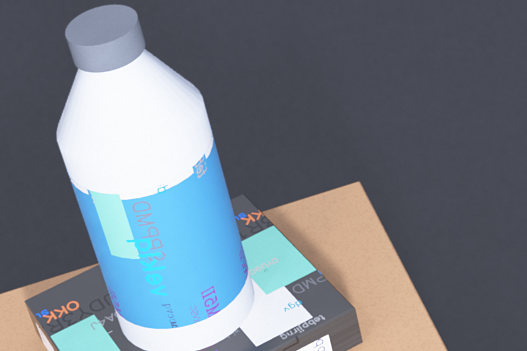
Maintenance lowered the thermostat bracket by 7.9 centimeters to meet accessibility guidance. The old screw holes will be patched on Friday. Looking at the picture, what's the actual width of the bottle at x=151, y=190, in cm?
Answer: 6.2
